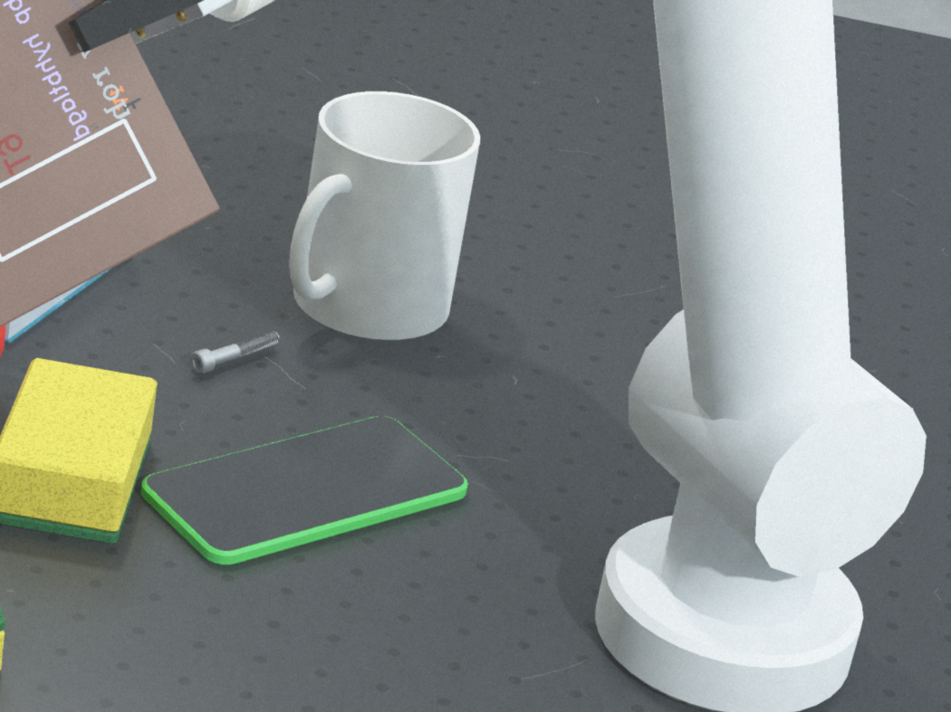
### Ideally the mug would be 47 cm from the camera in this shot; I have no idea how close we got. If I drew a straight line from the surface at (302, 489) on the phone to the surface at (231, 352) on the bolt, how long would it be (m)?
0.13 m

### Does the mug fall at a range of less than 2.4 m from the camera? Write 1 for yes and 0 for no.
1

